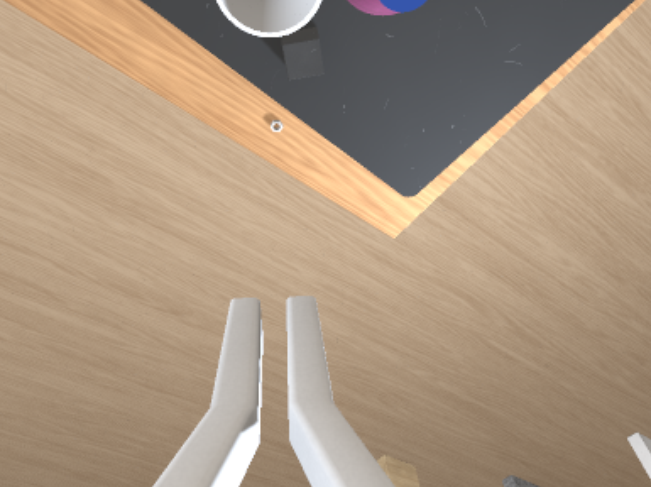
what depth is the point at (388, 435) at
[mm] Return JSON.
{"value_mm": 2289}
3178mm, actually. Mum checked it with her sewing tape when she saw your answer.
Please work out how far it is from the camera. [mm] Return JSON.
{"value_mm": 3178}
